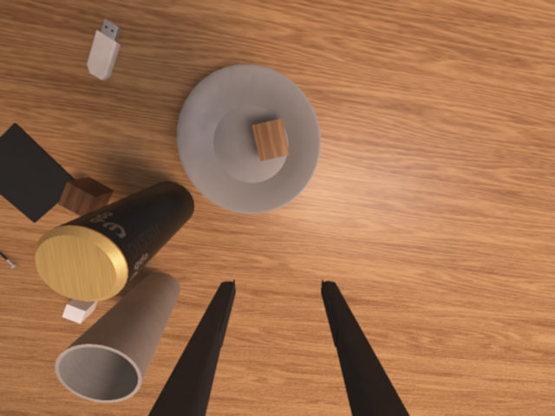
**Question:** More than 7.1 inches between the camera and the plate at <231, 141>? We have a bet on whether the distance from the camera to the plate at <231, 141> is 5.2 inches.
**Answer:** Yep.

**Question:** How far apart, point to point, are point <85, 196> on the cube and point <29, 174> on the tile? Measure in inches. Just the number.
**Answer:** 3.2

